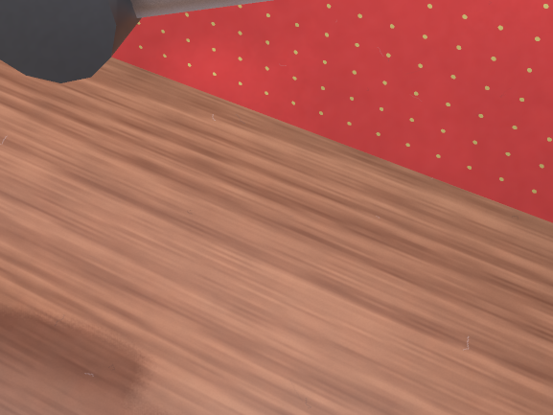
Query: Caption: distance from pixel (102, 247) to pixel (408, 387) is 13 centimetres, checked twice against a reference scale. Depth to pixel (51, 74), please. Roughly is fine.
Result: 23 centimetres
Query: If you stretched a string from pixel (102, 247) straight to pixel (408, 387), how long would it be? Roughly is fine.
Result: 13 centimetres
